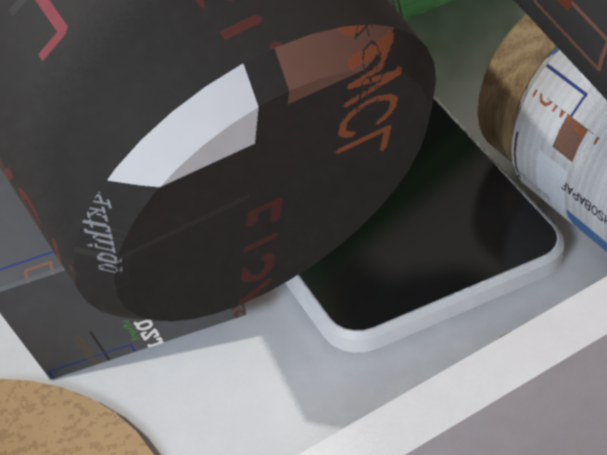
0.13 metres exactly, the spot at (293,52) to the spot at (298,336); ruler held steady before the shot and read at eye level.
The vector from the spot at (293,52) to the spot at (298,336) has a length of 0.13 metres.
